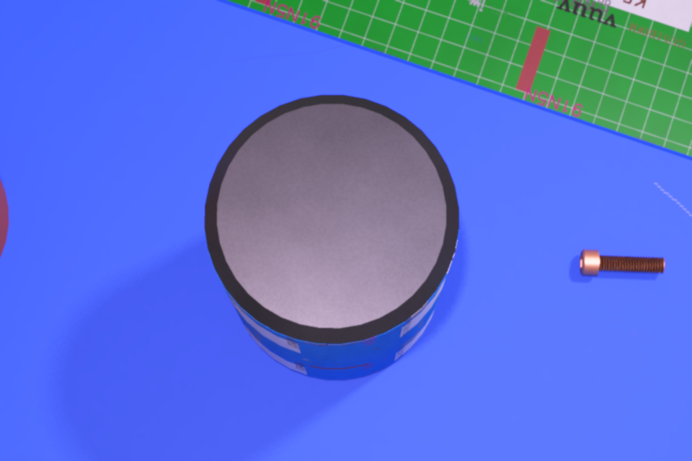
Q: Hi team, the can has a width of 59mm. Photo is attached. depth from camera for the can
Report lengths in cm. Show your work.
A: Real size = 5.9 cm (from the question)
Opposite edges: (208, 191), (445, 276)
Size in pixels = √((445 - 208)² + (276 - 191)²) = 252 px
Focal length ≈ 1500 px
Distance from the camera = focal length · real size / size in pixels = 1500 · 5.9 / 252 = 35.1 cm
